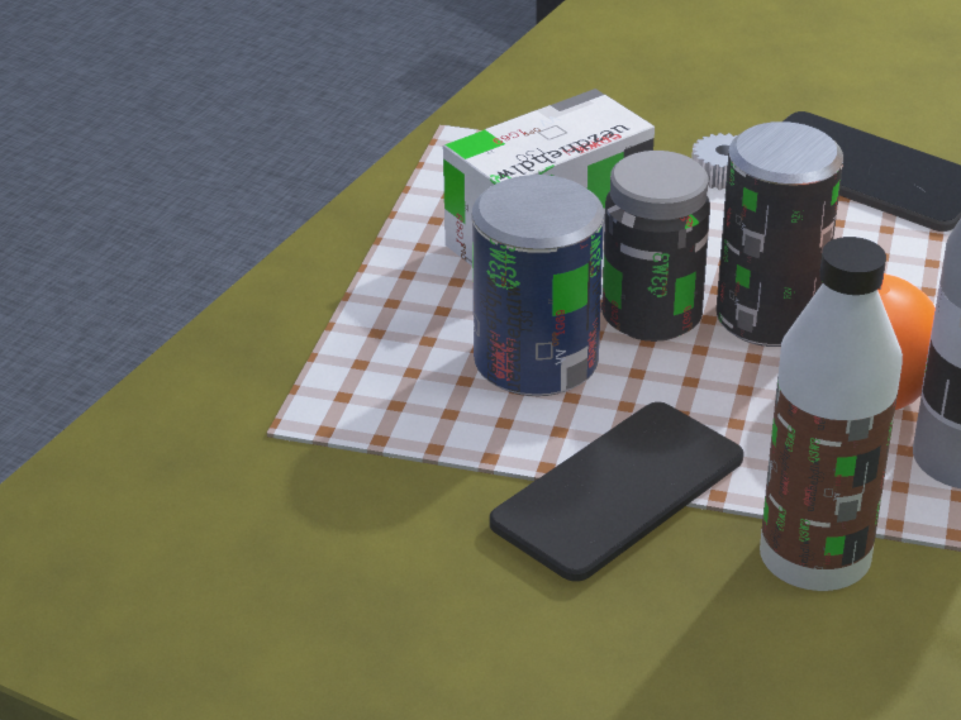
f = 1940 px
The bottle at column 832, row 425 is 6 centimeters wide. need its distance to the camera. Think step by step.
Actual size: about 6.0 cm (as stated)
Endpoints: (775, 406), (893, 420)
Size in pixels = sqrt((893 - 775)^2 + (420 - 406)^2) = 119 px
Distance from the camera = focal length * actual size / size in pixels = 1940 * 6.0 / 119 = 97.8 cm
